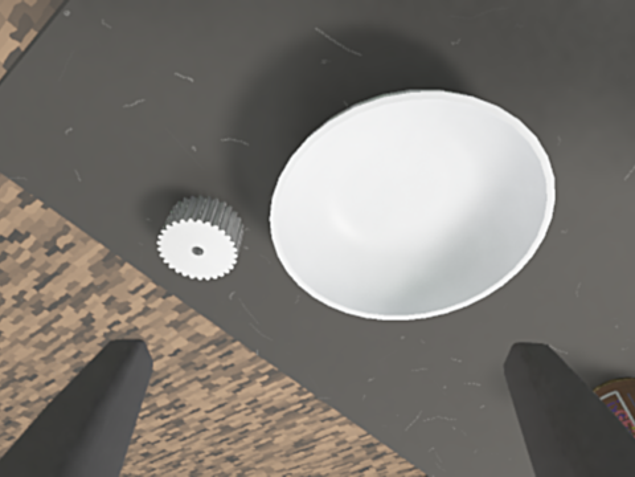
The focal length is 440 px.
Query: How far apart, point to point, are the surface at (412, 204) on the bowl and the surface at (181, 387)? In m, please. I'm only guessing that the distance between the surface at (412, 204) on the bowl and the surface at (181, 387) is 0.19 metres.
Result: 1.657 metres
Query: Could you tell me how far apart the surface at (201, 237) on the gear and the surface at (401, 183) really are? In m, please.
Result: 0.116 metres
